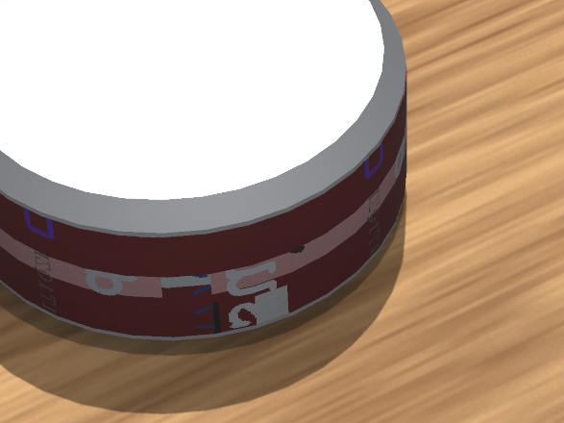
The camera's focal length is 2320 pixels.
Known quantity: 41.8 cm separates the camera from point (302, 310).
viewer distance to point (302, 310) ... 41.8 cm
